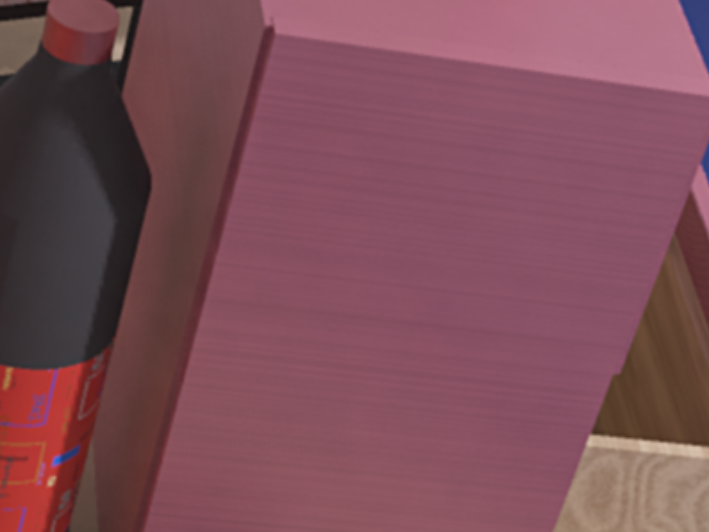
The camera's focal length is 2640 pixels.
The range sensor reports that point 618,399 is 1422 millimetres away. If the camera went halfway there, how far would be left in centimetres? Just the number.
71.1
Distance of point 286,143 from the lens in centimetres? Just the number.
107.7
